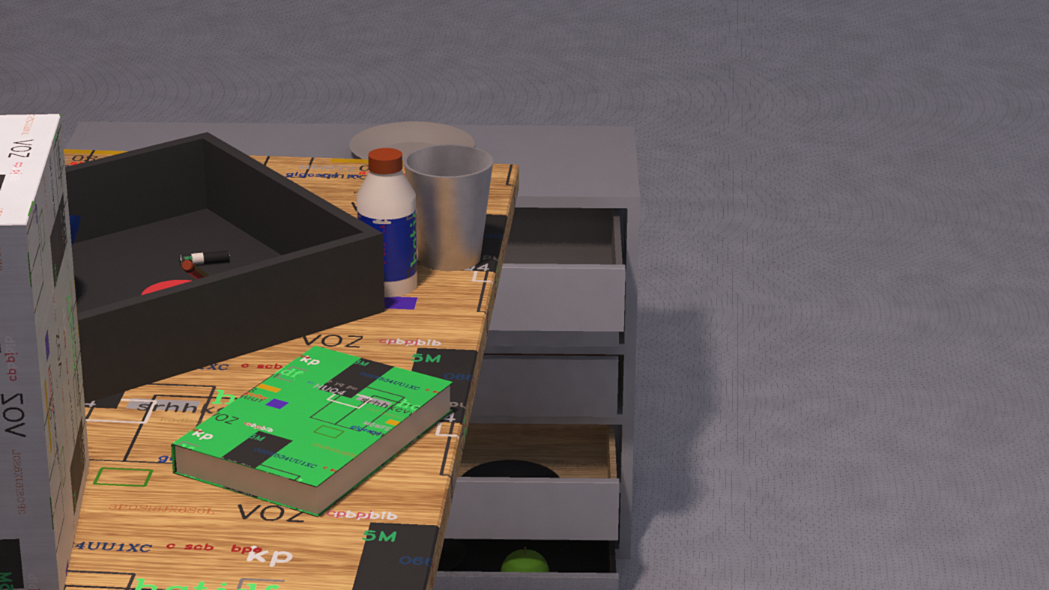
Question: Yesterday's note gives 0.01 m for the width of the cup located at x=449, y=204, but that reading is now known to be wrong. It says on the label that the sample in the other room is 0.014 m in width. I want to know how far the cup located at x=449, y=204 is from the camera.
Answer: 2.15 m

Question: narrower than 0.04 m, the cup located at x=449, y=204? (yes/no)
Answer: no

